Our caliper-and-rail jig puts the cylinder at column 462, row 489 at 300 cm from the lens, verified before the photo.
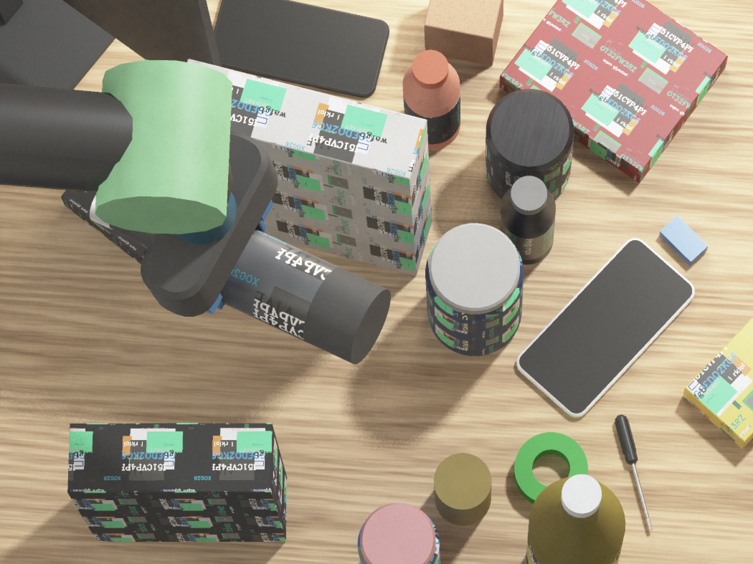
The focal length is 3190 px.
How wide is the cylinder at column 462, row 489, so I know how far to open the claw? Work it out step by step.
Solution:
Depth = 300.0 cm (your figure)
Edges: (434, 489), (490, 489)
Apparent size = 490 - 434 = 56 px
Physical size = depth · apparent size / focal length = 300.0 · 56 / 3190 = 5.3 cm
